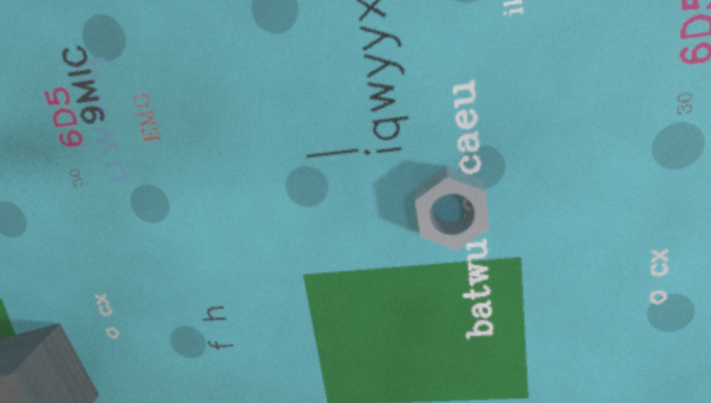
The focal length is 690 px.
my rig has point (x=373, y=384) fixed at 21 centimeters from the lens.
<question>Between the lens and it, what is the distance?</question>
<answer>21 centimeters</answer>
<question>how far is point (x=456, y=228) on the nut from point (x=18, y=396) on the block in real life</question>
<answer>roughly 13.3 centimeters</answer>
